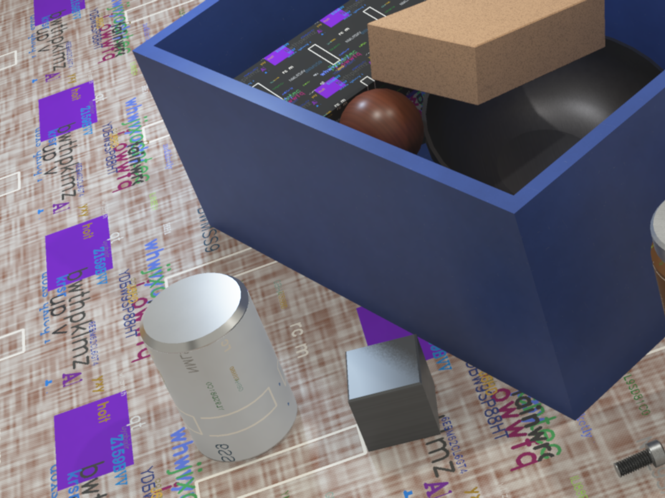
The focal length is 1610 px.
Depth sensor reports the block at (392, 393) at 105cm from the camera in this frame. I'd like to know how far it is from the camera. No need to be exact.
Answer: 105cm.
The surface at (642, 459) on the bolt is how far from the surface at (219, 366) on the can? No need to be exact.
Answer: 28cm.
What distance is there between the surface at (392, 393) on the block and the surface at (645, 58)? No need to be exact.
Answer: 36cm.
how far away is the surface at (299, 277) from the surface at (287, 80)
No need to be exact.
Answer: 15cm.
